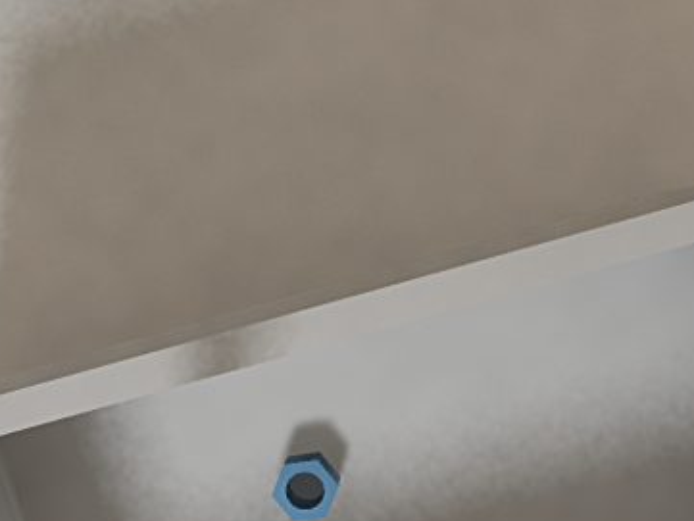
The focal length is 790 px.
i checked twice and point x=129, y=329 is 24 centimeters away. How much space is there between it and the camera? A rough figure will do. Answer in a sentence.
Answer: It's 24 centimeters, as stated.
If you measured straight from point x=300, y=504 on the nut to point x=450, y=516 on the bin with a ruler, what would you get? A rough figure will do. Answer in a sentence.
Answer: It comes to 5 centimeters.
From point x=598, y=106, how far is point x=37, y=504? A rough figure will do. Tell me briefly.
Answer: 20 centimeters
